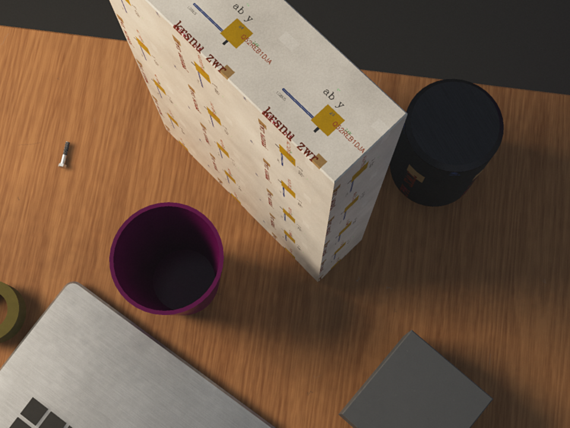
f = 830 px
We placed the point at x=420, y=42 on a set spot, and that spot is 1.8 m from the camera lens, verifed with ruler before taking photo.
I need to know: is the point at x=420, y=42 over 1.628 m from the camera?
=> Yes.
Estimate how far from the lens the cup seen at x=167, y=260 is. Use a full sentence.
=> The camera sees the cup seen at x=167, y=260 at a depth of 0.831 m.
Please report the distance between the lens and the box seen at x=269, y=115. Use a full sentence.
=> Along the camera's viewing axis, the box seen at x=269, y=115 is 0.495 m out.
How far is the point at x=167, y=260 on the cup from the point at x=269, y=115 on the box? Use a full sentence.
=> The vector from the point at x=167, y=260 on the cup to the point at x=269, y=115 on the box has a length of 0.368 m.
